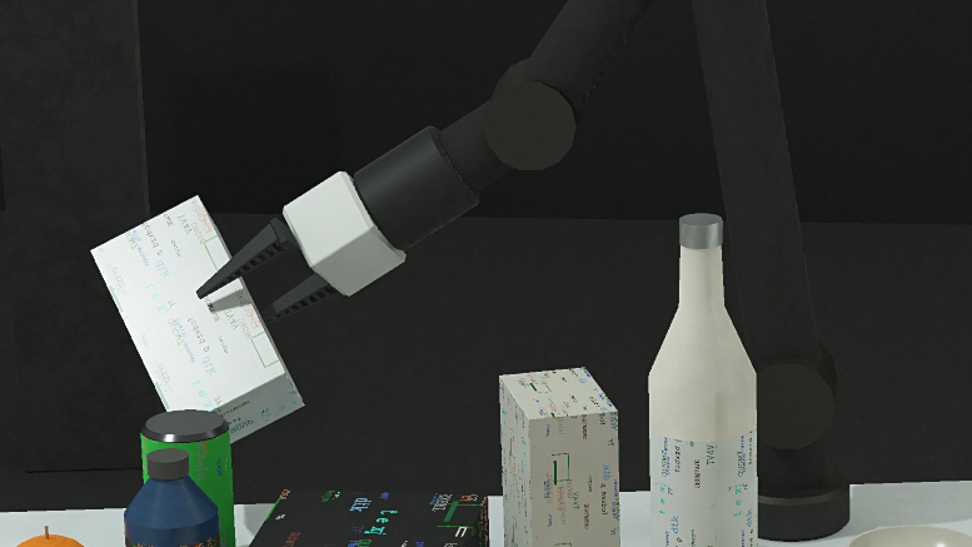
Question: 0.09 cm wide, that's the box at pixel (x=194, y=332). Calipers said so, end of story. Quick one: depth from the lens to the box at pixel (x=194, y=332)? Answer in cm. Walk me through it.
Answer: 0.09 cm can't be right, so I'll go by the picture.
Real span ≈ 9.4 cm
Edge pixels: (140, 356), (251, 300)
Span in pixels = √((251 − 140)² + (356 − 300)²) = 124 px
Focal length ≈ 3970 px
Depth = focal length × real span ÷ span in pixels = 3970 × 9.4 ÷ 124 = 301.0 cm
